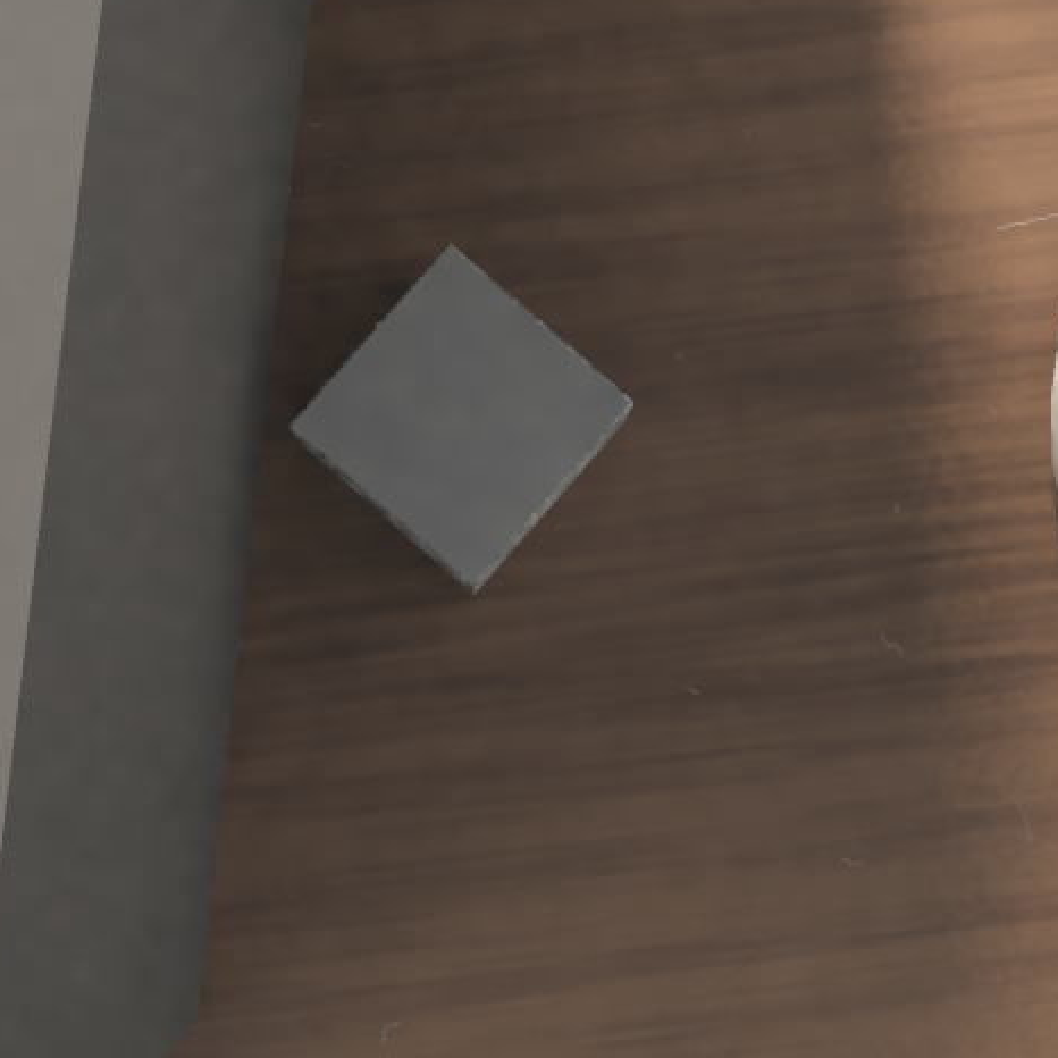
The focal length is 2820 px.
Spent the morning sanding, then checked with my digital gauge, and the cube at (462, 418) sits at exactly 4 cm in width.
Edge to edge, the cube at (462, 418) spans 4 cm.
